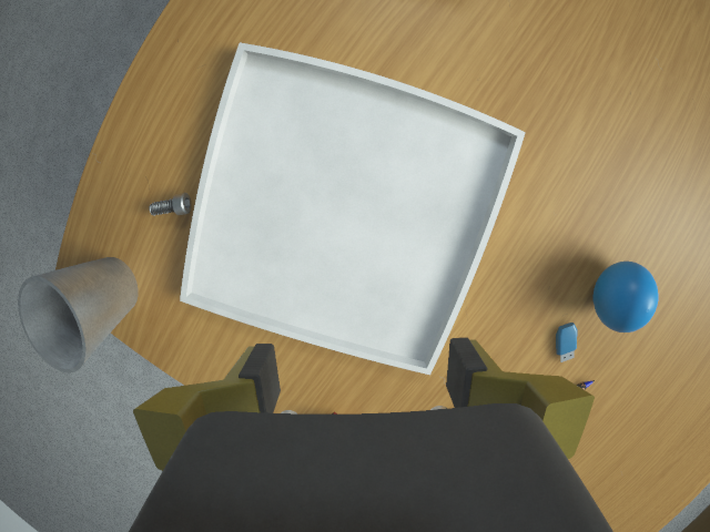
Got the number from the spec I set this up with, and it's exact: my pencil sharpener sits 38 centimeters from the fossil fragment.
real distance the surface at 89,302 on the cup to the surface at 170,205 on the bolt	9 centimeters
